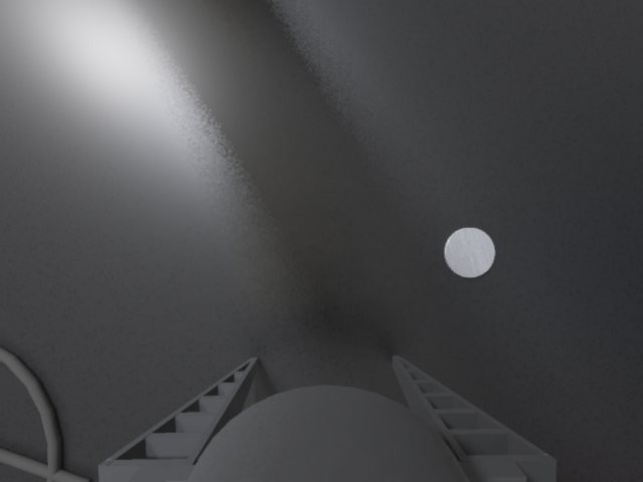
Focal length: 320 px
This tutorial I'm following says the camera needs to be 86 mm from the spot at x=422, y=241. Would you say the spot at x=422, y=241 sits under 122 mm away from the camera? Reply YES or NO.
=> NO.
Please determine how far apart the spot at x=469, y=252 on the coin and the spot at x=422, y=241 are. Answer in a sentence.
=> In the real scene, the spot at x=469, y=252 on the coin and the spot at x=422, y=241 are separated by 24 mm, point to point.
